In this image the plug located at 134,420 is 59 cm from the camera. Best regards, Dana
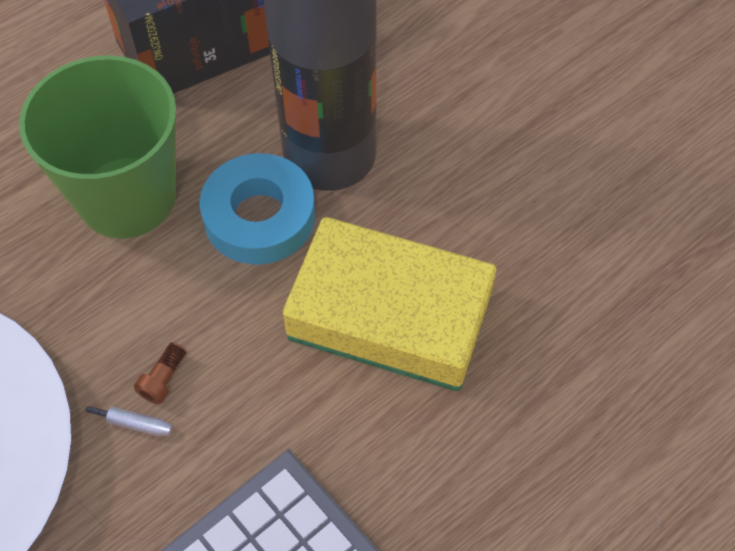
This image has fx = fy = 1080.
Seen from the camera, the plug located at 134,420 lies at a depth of 59 cm.
